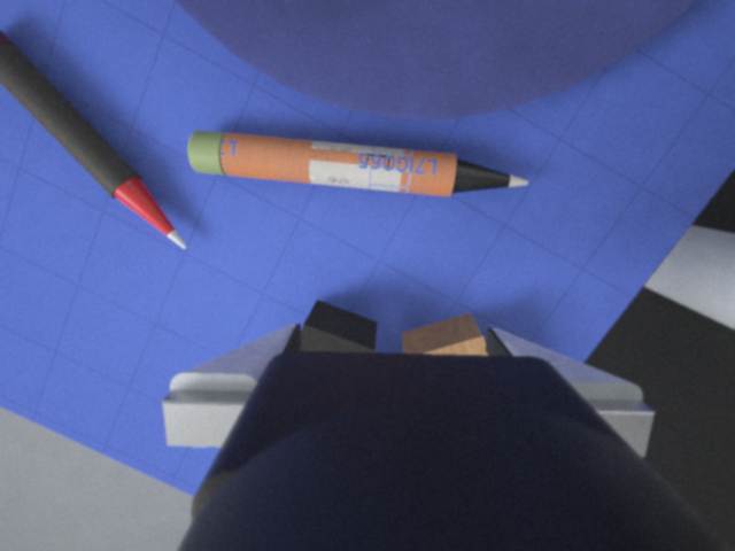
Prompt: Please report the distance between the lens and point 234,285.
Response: 8.2 in

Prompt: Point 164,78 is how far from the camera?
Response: 7.2 in

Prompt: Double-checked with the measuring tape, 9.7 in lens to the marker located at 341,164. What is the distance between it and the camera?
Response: 9.7 in

